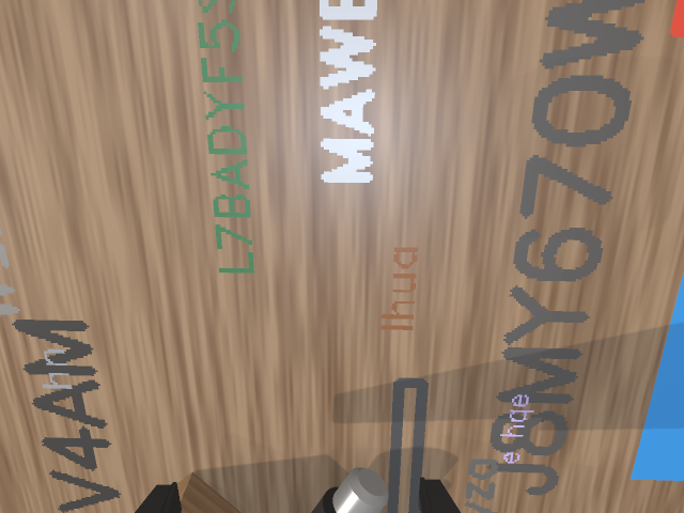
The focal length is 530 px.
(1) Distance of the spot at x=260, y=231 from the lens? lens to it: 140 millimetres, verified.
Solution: 140 millimetres
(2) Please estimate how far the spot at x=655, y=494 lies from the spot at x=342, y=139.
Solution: 148 millimetres
